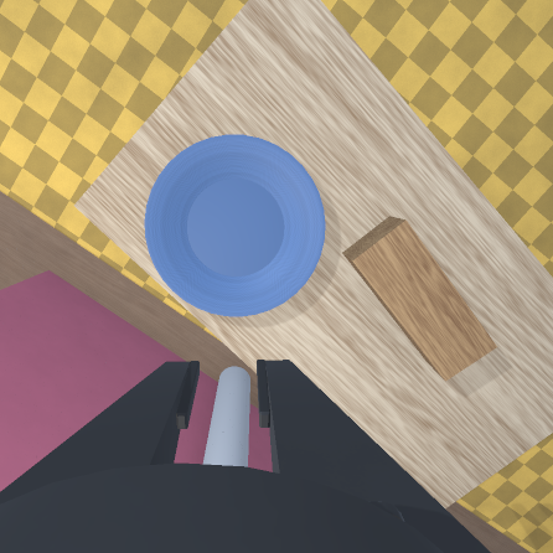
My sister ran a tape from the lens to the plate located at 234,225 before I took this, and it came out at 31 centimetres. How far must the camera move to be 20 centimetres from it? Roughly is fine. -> 11 centimetres
